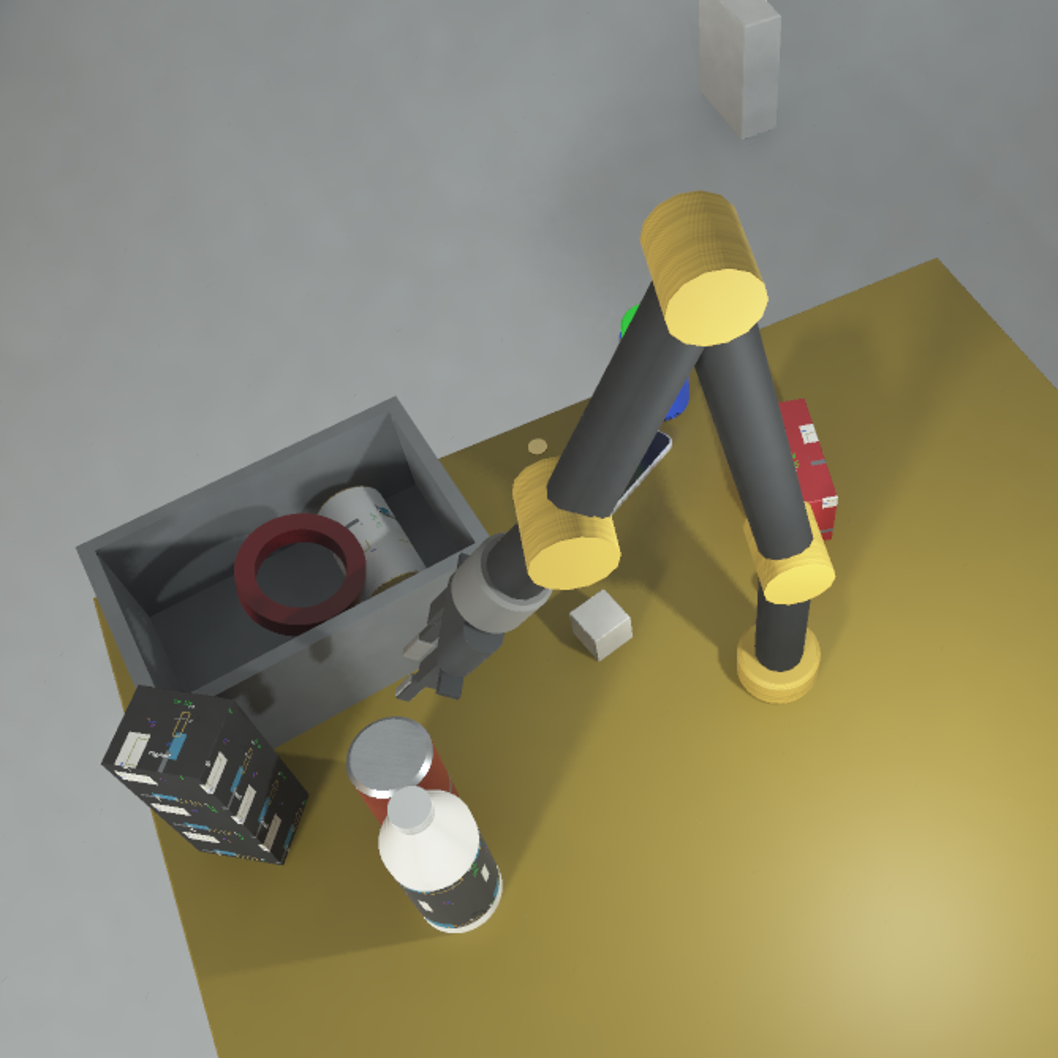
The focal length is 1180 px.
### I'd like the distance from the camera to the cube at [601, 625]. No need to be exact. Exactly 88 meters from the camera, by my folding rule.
Roughly 1.05 meters. The 88 meters figure must have the wrong number or unit.

